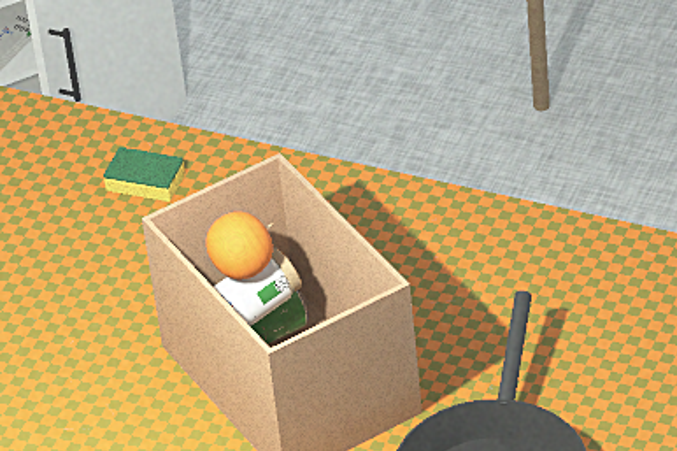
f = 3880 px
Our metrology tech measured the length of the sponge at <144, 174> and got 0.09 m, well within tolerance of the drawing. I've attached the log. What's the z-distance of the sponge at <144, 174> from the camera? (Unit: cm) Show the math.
True size = 9.0 cm, as given
Endpoints: (107, 167), (181, 180)
Apparent size = √((181 − 107)² + (180 − 167)²) = 75 px
Distance from the camera = focal length × true size ÷ apparent size = 3880 × 9.0 ÷ 75 = 465.6 cm
